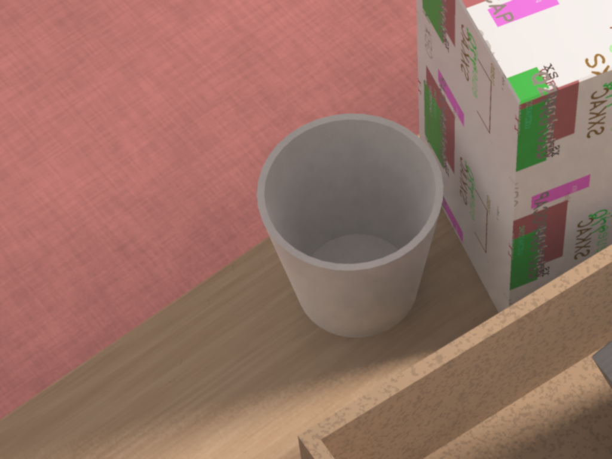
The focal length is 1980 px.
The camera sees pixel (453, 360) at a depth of 75.8 cm.
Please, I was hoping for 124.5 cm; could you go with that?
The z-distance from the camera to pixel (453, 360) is 75.8 cm.
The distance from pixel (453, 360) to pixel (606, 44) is 13.5 cm.
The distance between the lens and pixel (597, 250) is 82 cm.
